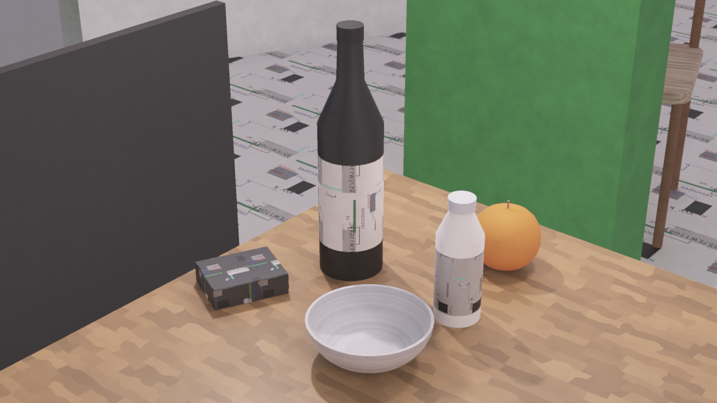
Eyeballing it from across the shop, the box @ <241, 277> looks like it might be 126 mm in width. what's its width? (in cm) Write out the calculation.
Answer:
Depth ≈ 125.8 cm
Edges: (200, 287), (283, 268)
Span in the image = √((283 − 200)² + (287 − 268)²) = 85 px
Focal length ≈ 1100 px
Physical span = depth × span in the image / focal length = 125.8 × 85 / 1100 = 9.7 cm
